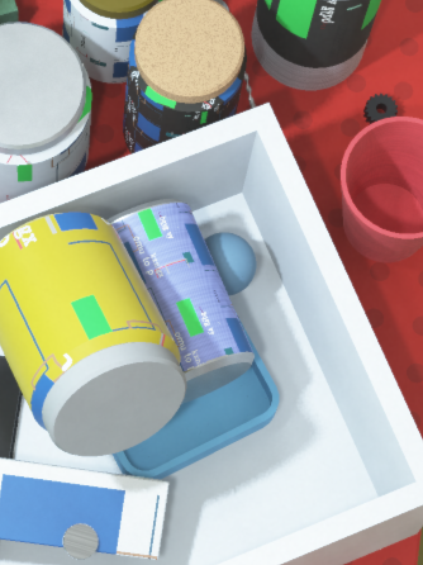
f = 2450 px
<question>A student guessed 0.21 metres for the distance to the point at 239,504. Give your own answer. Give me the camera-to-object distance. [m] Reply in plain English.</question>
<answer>About 1.53 metres.</answer>
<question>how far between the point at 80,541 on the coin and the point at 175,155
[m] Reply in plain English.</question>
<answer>Estimated: 0.24 metres.</answer>
